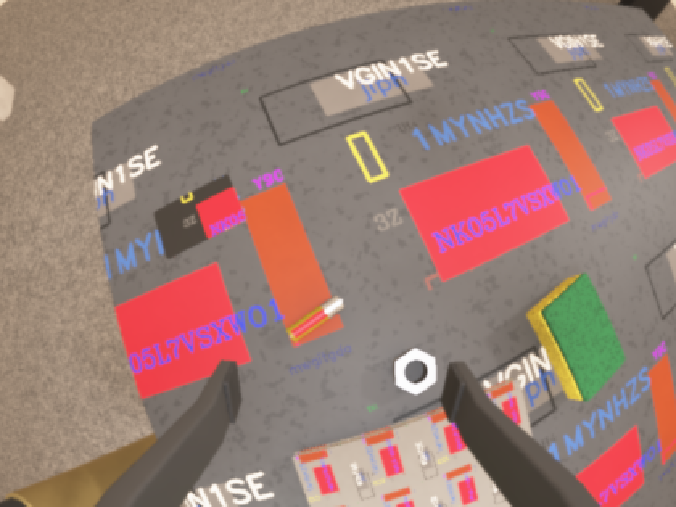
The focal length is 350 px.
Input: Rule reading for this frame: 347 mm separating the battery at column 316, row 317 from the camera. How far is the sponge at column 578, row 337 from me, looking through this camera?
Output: 317 mm
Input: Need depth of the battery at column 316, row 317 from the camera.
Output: 347 mm
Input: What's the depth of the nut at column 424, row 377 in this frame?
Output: 337 mm
